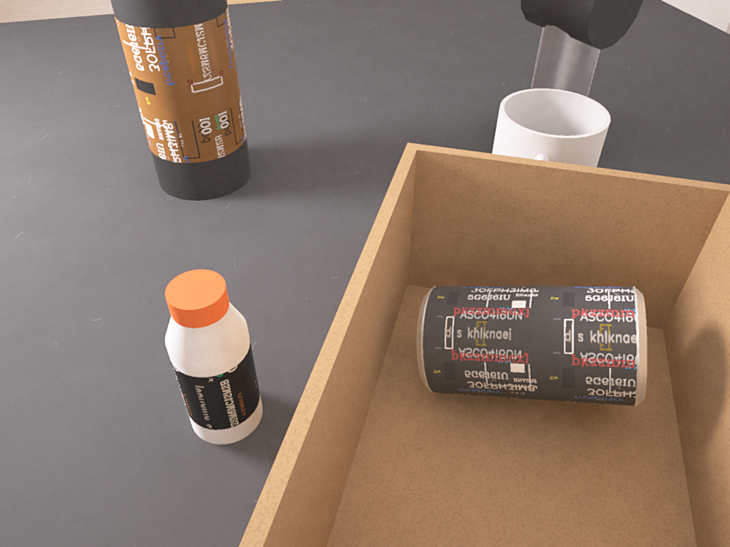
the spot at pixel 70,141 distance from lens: 62.8 centimeters
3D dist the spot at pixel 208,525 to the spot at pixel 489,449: 16.3 centimeters
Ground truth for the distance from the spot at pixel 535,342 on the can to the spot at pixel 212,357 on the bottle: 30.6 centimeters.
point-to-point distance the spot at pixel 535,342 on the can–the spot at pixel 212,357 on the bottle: 30.6 centimeters
